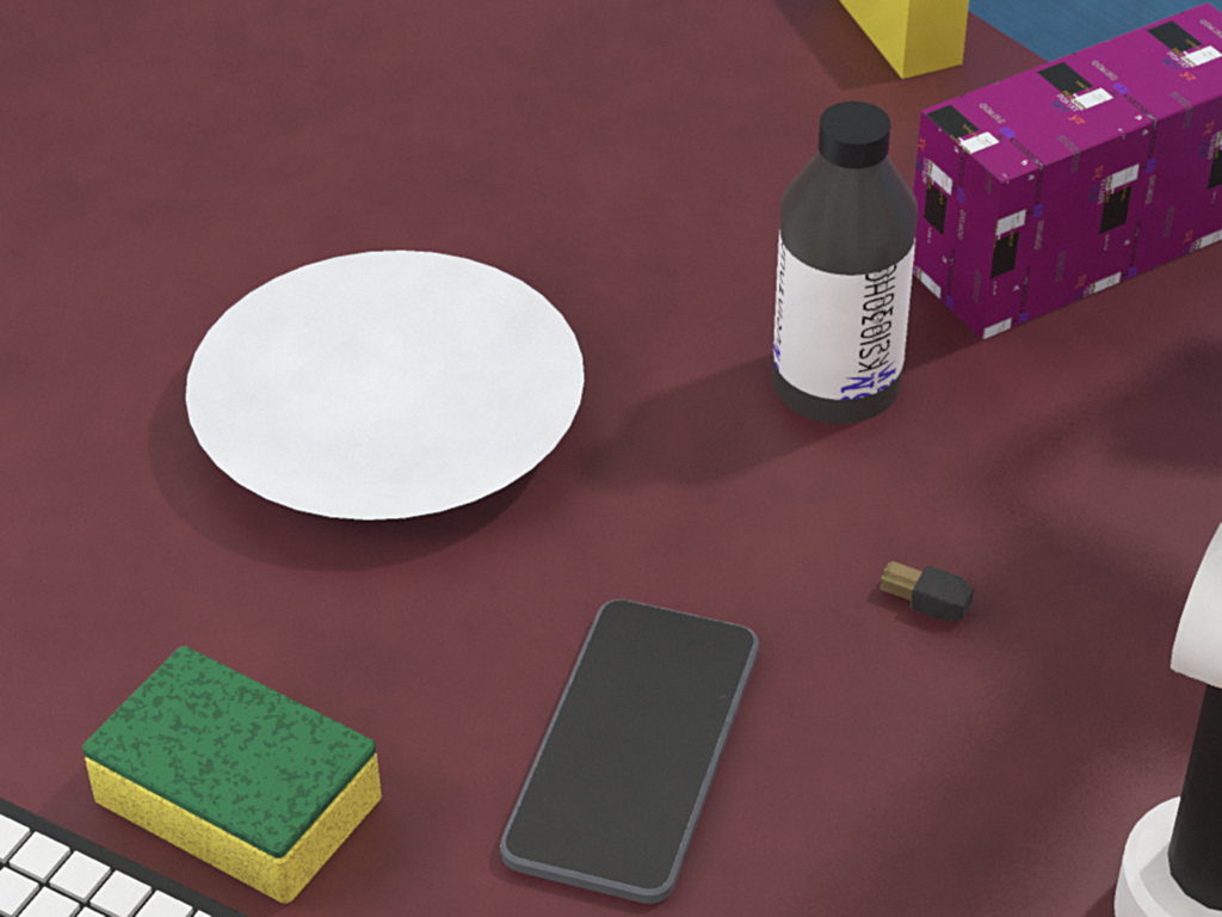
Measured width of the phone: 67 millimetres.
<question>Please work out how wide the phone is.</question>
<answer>67 millimetres</answer>
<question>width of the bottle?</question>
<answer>Approx. 55 millimetres</answer>
